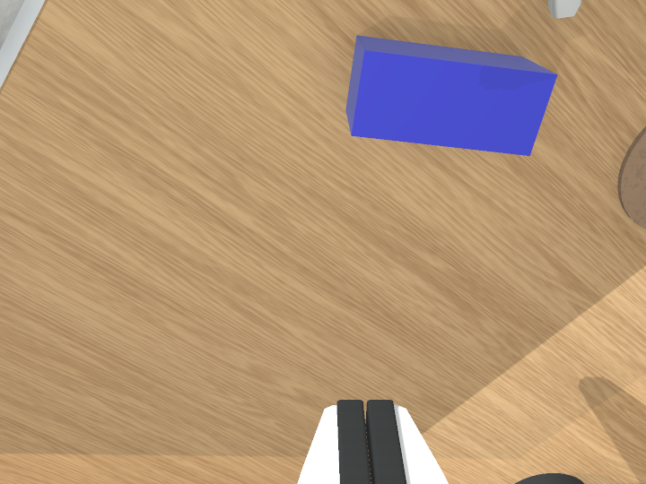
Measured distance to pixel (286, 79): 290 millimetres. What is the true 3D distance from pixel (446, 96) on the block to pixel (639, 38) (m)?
0.126
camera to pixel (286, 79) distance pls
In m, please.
0.29
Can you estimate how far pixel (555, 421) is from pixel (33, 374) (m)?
0.428
